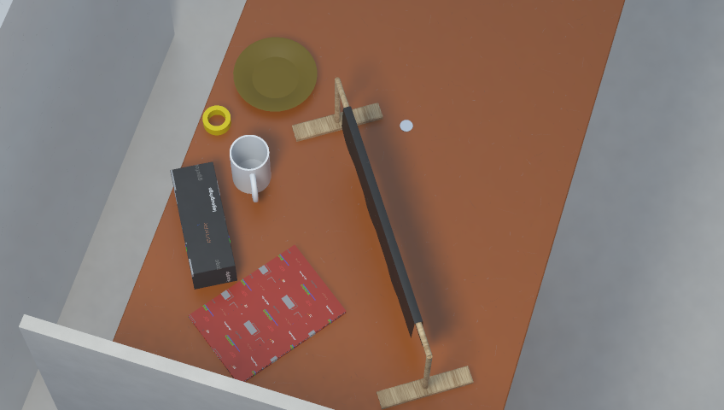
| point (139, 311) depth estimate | 310cm |
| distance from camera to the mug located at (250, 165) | 320cm |
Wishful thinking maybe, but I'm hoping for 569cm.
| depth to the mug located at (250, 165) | 320cm |
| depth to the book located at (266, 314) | 309cm |
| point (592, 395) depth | 383cm |
